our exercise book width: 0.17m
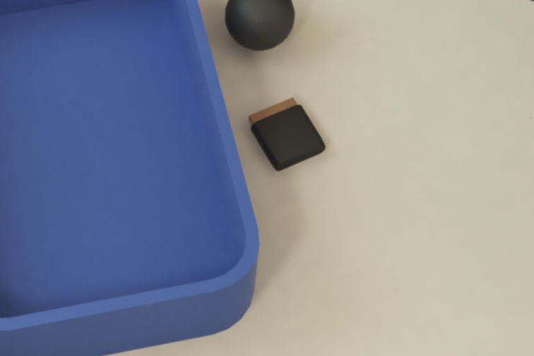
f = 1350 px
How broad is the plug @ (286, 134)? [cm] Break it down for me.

Depth ≈ 79.6 cm
Opposite edges: (261, 148), (310, 119)
Span in pixels = √((310 − 261)² + (148 − 119)²) = 57 px
True span = depth × span in pixels ÷ focal length = 79.6 × 57 ÷ 1350 = 3.4 cm
